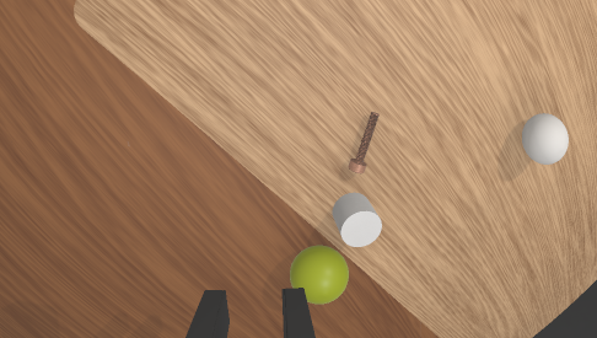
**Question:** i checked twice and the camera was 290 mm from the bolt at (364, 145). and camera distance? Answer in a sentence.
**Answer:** The answer is 290 mm.

